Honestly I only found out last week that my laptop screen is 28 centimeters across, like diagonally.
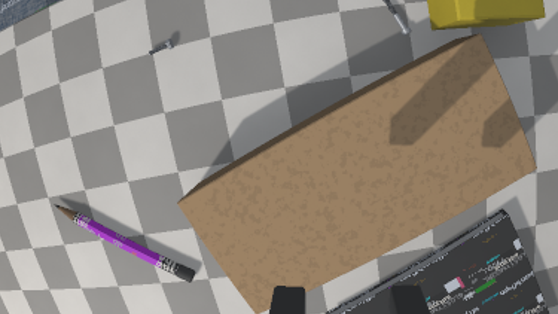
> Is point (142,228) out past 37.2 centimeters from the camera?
no
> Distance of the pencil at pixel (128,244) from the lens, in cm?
The depth is 28.1 centimeters.
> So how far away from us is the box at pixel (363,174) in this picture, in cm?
Roughly 20.9 centimeters from the viewpoint.
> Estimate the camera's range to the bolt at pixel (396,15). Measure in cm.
The depth is 22.7 centimeters.
